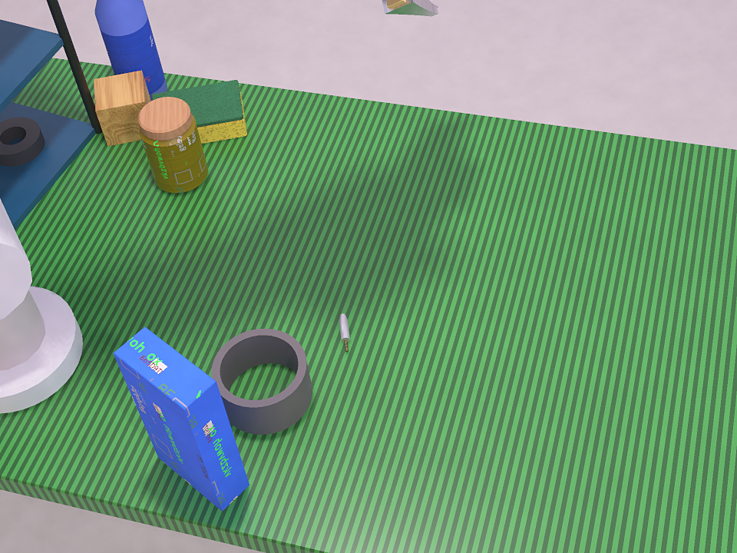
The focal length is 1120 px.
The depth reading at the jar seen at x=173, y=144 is 124.2 centimetres.
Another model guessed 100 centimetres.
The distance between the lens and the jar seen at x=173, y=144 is 124.2 centimetres.
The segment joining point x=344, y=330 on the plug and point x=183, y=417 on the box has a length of 26.7 centimetres.
